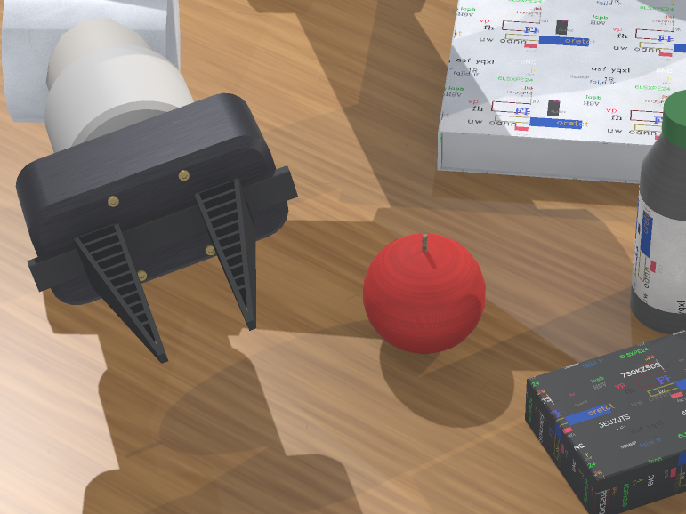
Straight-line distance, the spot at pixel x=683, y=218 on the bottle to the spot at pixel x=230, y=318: 0.237m.
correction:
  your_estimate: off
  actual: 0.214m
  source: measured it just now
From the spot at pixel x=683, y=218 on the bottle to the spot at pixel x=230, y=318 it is 0.214m.
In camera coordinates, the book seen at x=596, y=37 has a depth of 1.276m.
